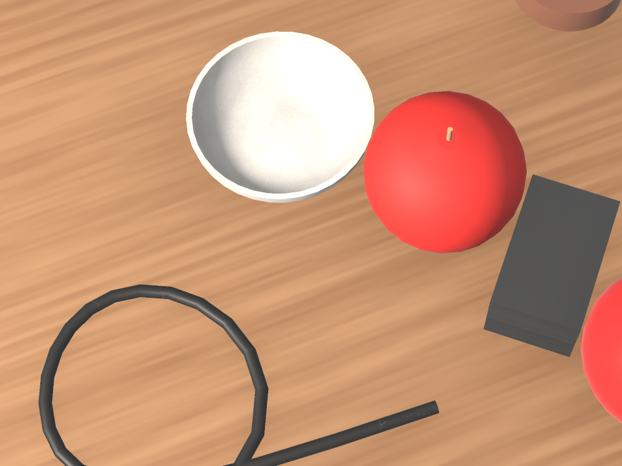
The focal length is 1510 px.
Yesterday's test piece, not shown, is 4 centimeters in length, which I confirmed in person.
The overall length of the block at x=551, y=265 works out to 8.1 centimeters.
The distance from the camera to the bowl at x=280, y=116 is 80.8 centimeters.
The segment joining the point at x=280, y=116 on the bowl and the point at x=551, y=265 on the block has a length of 17.3 centimeters.
